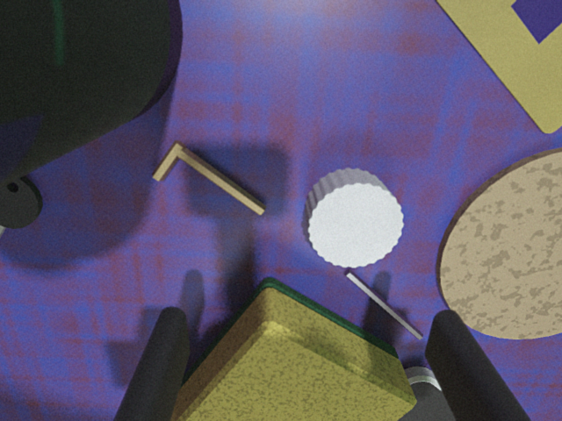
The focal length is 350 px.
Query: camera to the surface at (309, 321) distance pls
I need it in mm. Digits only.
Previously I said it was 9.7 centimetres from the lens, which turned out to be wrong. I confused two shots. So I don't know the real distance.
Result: 134
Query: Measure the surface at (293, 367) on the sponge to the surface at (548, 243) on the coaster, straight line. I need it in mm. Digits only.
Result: 107
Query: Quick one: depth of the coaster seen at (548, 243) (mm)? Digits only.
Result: 136
